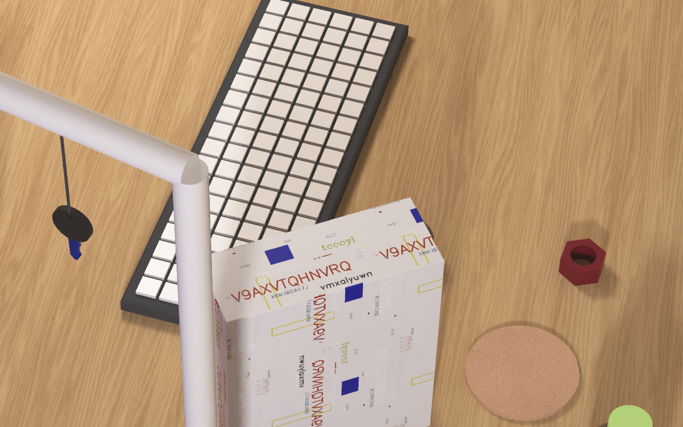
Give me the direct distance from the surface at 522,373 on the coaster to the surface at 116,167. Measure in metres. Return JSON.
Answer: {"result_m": 0.38}
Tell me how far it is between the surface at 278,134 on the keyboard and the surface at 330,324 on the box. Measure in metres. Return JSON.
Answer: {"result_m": 0.34}
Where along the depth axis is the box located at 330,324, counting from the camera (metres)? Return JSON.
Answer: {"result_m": 1.57}
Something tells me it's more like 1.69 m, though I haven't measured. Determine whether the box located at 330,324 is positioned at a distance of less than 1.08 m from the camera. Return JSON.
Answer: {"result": false}
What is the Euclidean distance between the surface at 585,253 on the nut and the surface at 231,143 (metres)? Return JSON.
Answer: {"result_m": 0.3}
